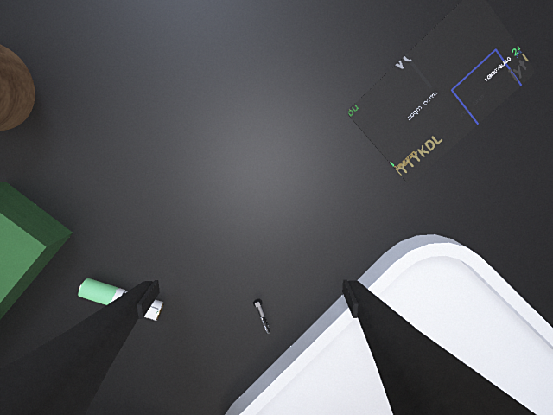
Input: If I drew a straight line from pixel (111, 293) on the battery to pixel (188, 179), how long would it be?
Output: Around 3 inches
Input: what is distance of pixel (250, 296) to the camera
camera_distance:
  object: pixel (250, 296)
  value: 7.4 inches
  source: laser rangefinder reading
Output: 7.4 inches
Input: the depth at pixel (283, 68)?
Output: Around 6.4 inches
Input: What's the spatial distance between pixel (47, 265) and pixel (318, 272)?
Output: Around 5.8 inches
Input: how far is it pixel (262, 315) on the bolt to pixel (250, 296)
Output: Around 0.5 inches
